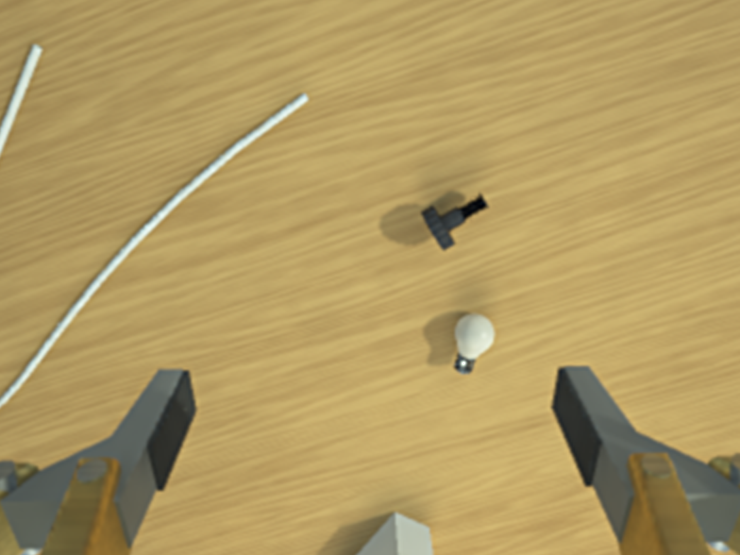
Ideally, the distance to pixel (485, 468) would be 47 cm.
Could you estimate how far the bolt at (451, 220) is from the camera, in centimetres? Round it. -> 33 cm
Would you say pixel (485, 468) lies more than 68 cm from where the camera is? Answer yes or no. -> no
